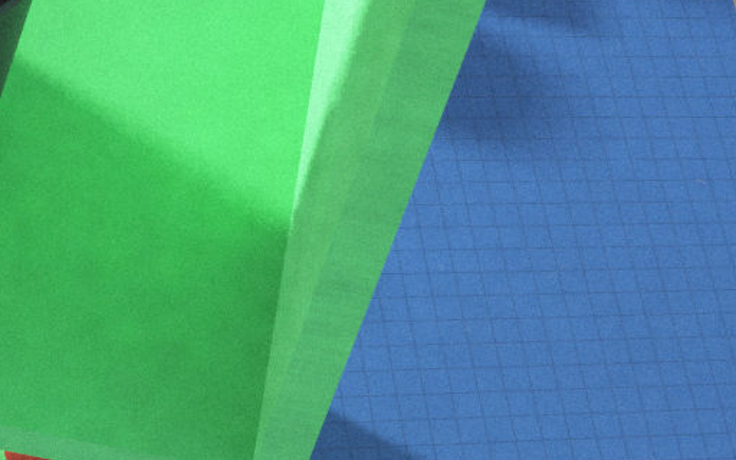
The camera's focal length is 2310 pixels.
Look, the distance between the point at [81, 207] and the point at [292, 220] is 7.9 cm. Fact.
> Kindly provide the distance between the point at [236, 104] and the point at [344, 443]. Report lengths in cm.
35 centimetres
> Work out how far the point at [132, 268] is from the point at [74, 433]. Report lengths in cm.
7.3 centimetres
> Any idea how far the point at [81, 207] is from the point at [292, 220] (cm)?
7.9 centimetres
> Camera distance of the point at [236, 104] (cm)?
90.6 centimetres
